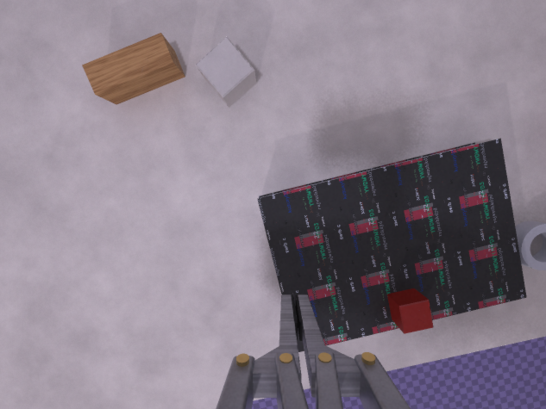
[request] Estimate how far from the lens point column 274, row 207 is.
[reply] 268 mm.
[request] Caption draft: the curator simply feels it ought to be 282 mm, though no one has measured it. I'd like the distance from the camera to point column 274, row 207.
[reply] 268 mm.
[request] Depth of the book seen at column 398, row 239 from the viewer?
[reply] 272 mm.
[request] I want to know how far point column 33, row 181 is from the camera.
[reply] 296 mm.
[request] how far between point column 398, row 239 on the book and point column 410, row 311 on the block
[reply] 66 mm.
